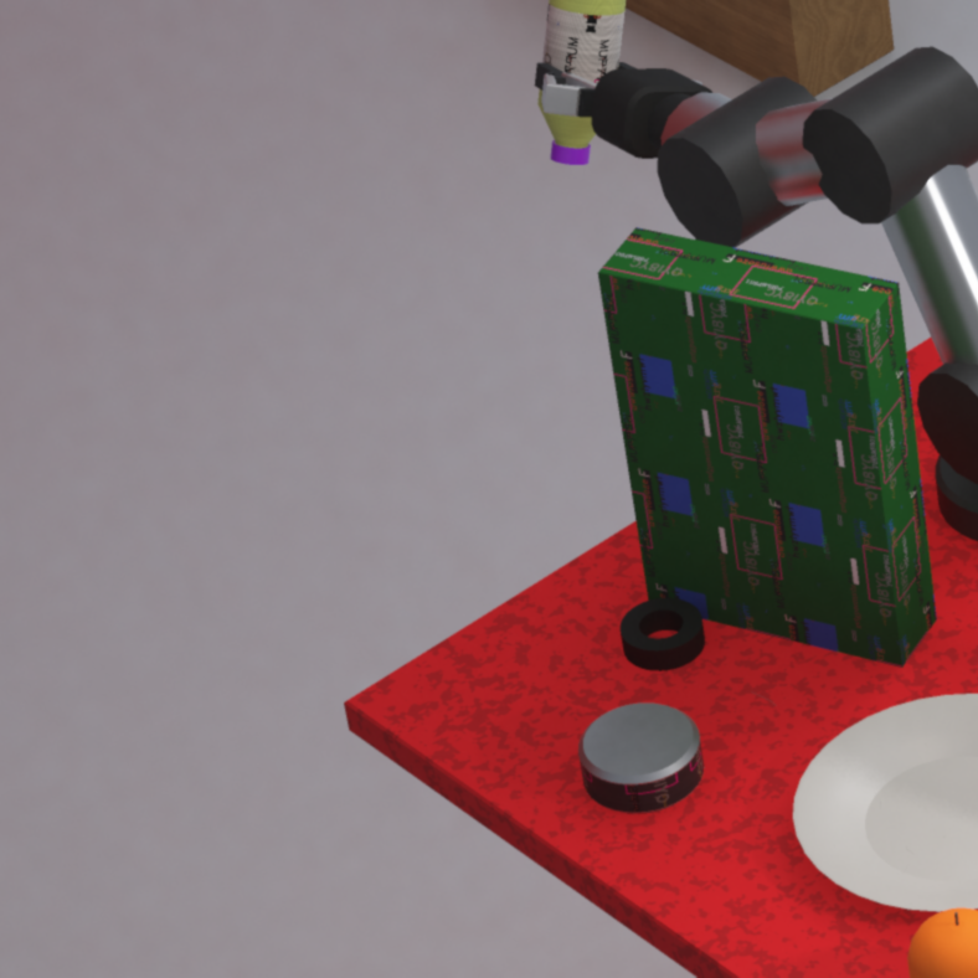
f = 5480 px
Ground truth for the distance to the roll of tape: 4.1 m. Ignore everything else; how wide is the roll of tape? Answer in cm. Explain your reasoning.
Distance ≈ 410.0 cm (given)
Edges: (621, 634), (704, 634)
Size in the image = 704 − 621 = 83 px
Actual size = distance × size in the image ÷ focal length = 410.0 × 83 ÷ 5480 = 6.2 cm
